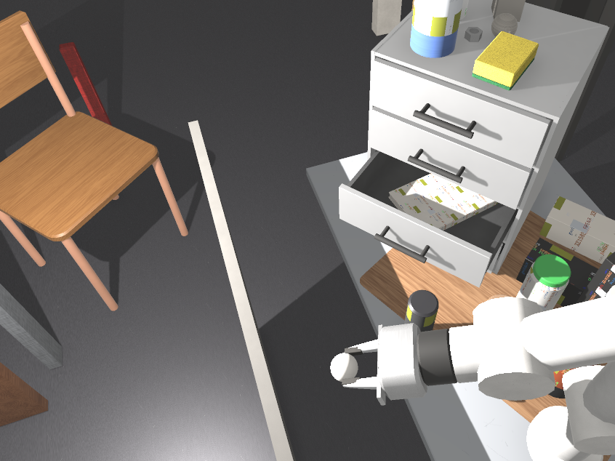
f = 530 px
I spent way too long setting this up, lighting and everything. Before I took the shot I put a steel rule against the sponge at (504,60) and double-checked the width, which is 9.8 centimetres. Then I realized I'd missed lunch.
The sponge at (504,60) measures 9.8 centimetres across.
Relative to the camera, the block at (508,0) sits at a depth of 123 centimetres.
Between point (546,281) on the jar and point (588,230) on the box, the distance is 32.1 centimetres.
